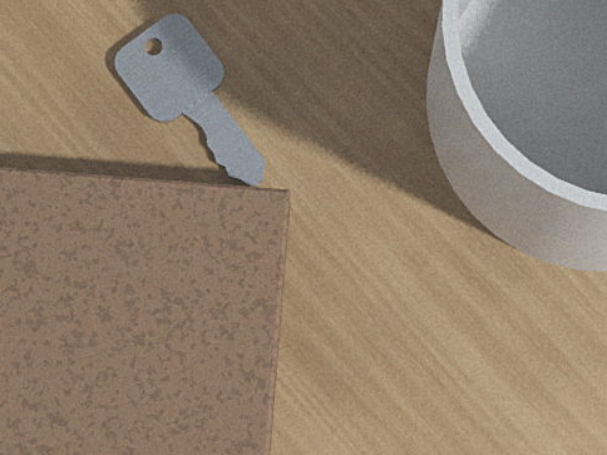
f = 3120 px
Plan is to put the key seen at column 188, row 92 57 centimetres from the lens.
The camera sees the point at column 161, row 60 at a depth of 68 centimetres.
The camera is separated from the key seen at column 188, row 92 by 68 centimetres.
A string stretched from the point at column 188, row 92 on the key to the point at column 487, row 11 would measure 7 centimetres.
